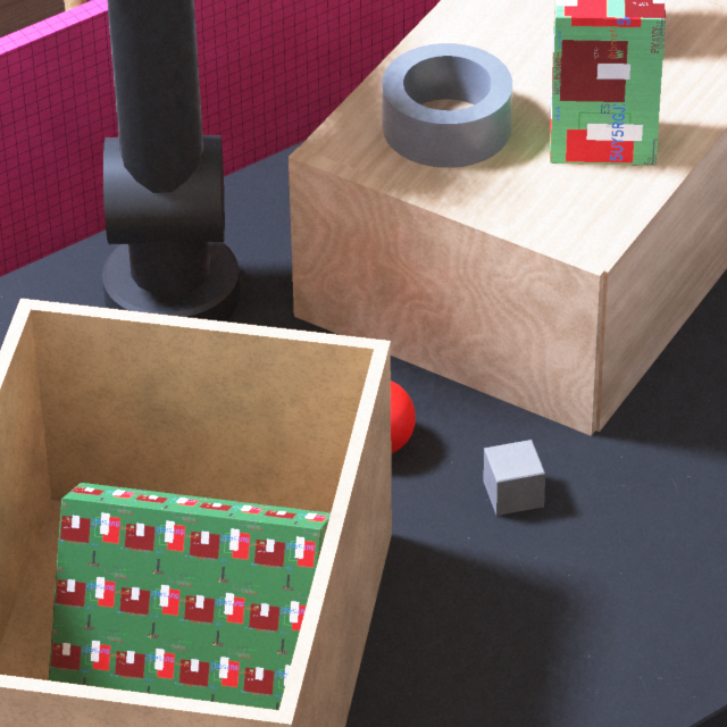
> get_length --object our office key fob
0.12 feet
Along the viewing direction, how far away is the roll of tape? roughly 8.8 feet
